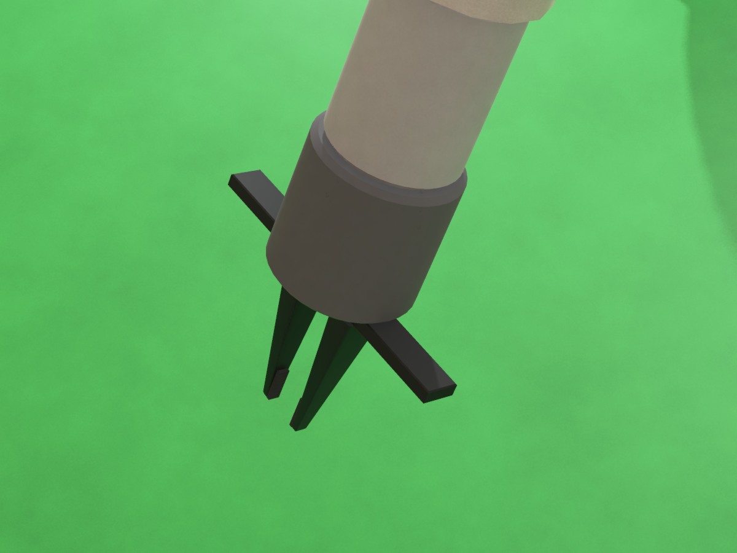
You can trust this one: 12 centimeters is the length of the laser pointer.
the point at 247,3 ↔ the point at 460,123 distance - 44.1 centimeters
